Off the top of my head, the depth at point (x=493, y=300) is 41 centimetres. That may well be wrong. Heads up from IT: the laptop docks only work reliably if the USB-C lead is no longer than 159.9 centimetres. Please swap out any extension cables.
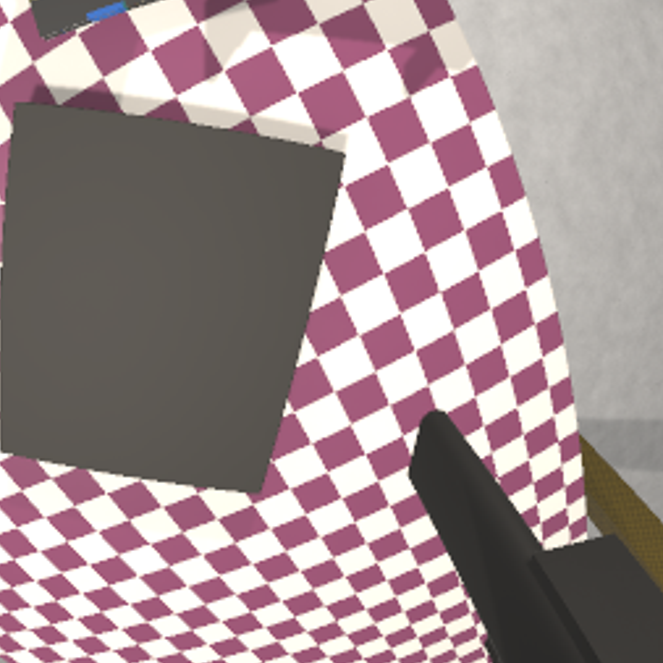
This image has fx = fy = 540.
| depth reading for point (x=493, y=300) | 35.8 centimetres |
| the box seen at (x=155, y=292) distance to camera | 27.9 centimetres |
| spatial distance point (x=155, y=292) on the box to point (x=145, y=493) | 16.8 centimetres |
